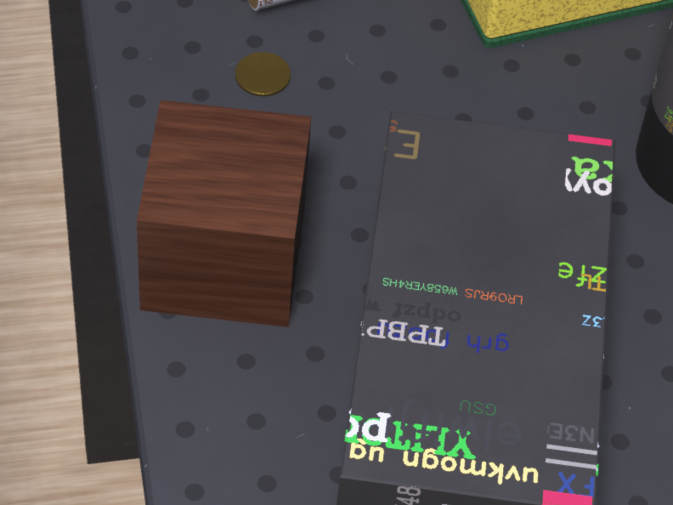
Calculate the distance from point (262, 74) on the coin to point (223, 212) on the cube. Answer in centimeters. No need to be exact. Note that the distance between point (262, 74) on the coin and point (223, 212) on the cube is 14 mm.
About 14 centimetres, going by the photo. Is 14 mm a typo?
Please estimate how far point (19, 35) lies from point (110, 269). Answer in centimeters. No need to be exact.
55 centimetres.
